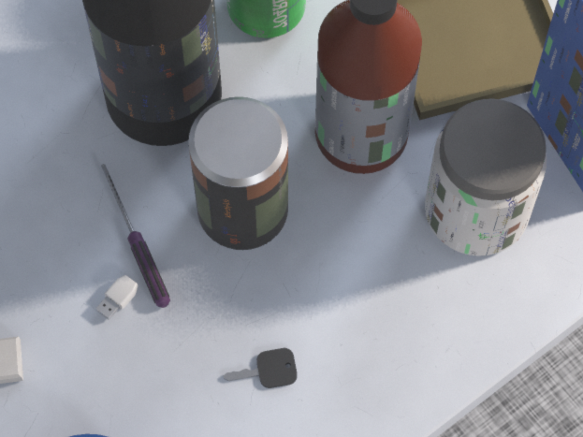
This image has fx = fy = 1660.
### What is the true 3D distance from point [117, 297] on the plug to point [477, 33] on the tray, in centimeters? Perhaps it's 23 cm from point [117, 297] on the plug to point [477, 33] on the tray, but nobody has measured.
Estimated: 34.1 cm.

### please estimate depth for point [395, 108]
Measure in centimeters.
I'd say 113.3 cm.

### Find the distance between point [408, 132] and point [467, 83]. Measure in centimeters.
~7 cm

